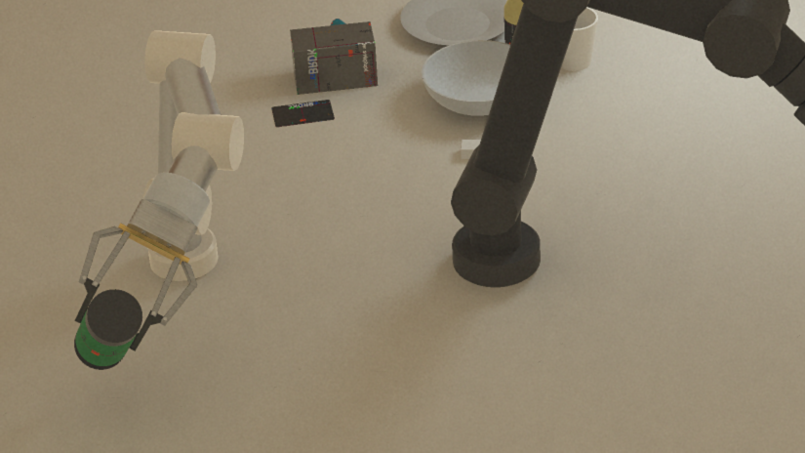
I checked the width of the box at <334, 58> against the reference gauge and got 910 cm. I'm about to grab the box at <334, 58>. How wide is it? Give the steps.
910 cm can't be right, so I'll go by the picture.
Depth ~ 323.7 cm
Opposite edges: (292, 62), (375, 53)
Size in the image = sqrt((375 - 292)**2 + (62 - 53)**2) = 83 px
Focal length ~ 2220 px
True size = depth * size in the image / focal length = 323.7 * 83 / 2220 = 12.1 cm
